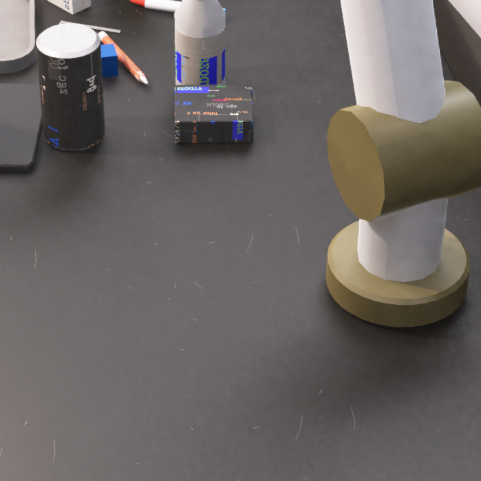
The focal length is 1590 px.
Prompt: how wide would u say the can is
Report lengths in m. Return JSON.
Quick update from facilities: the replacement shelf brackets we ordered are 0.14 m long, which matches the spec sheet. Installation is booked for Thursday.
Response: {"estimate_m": 0.06}

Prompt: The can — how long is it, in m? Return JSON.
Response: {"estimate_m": 0.13}

